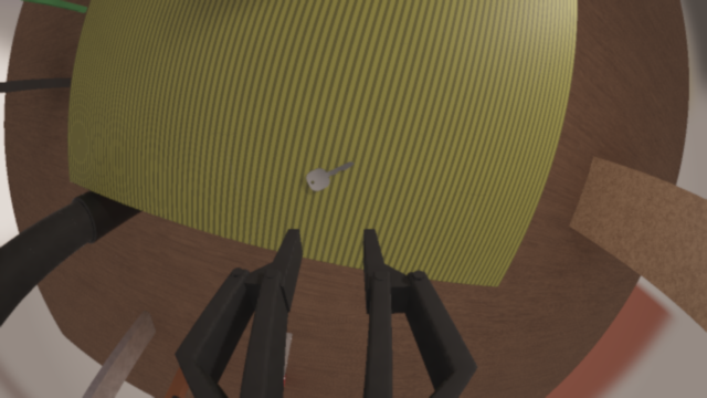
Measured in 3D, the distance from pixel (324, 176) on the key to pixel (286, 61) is 0.133 metres.
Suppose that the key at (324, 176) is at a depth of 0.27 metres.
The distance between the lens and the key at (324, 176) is 0.27 metres.
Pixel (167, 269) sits 1.32 metres from the camera.
